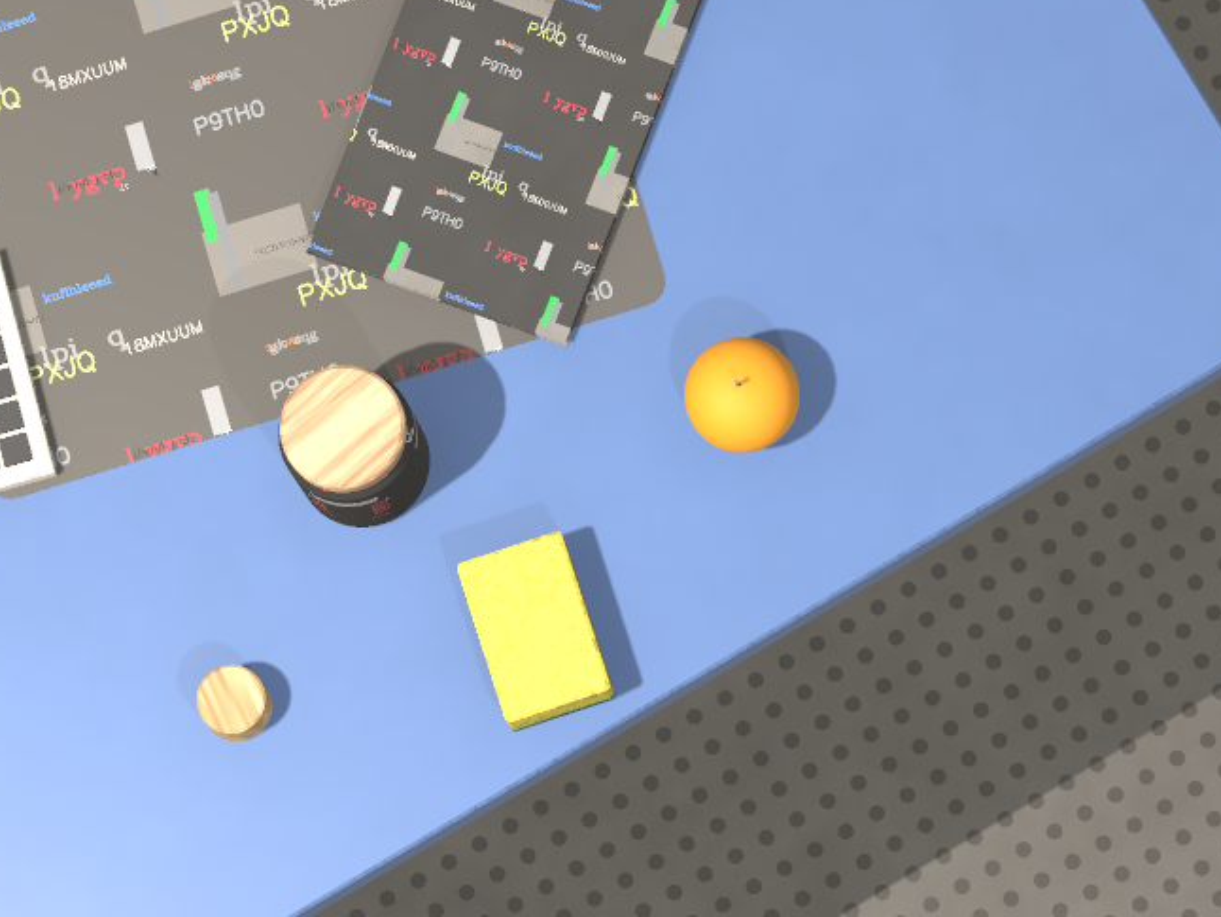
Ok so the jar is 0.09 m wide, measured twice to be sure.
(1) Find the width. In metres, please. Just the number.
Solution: 0.09
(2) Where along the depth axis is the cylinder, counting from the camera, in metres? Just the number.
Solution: 6.09
